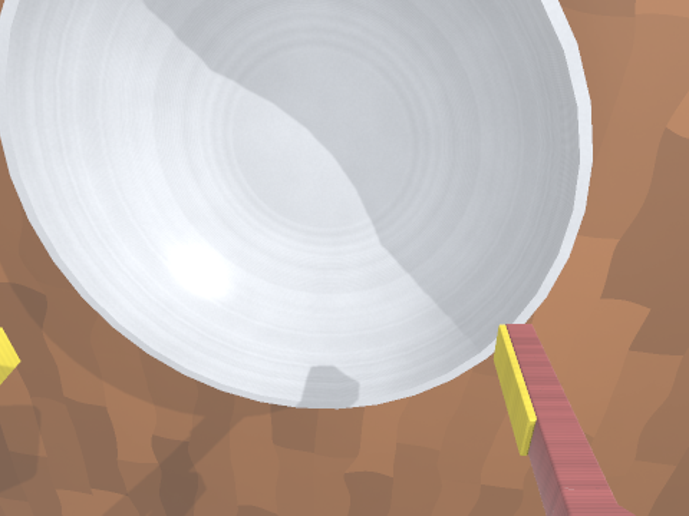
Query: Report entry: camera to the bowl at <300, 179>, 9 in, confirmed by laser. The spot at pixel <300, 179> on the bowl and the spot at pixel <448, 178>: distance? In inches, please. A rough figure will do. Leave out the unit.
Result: 3
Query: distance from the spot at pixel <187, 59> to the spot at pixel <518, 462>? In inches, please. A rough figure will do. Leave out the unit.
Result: 11
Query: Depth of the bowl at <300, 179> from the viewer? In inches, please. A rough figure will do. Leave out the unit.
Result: 9
